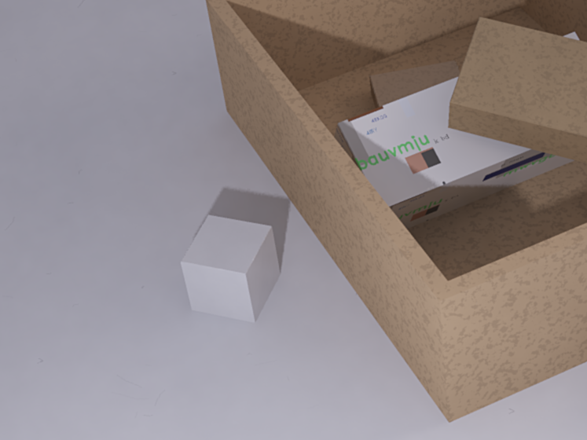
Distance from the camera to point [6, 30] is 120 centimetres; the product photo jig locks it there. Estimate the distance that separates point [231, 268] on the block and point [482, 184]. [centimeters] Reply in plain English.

A string stretched from point [231, 268] on the block to point [482, 184] would measure 17.4 centimetres.

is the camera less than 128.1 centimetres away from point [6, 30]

yep

